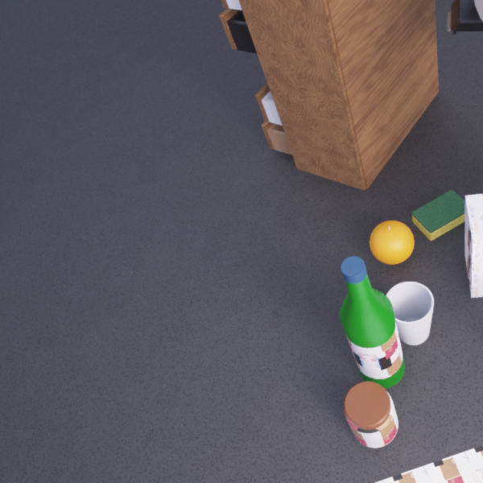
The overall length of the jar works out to 4 inches.
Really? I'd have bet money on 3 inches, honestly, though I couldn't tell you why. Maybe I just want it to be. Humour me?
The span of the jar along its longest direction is 4 inches.
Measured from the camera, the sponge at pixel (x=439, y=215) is 39 inches away.
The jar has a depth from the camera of 29 inches.
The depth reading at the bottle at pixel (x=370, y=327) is 27 inches.
